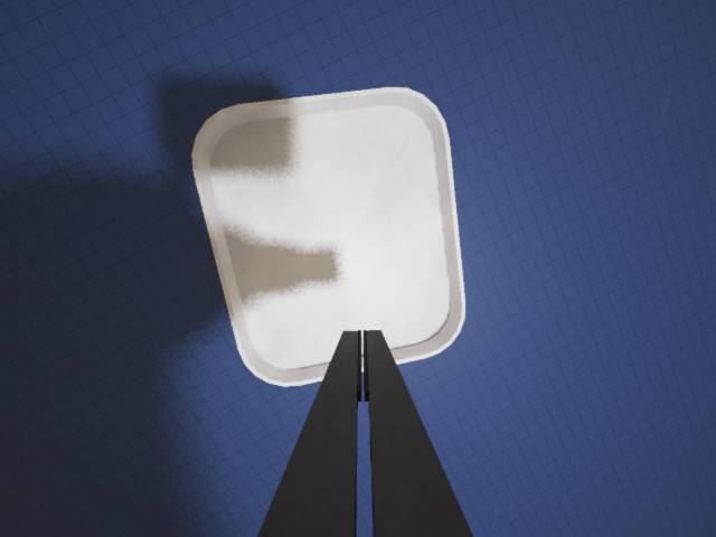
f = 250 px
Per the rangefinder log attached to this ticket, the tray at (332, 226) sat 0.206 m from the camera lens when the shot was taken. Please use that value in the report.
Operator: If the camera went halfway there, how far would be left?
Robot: 0.103 m.
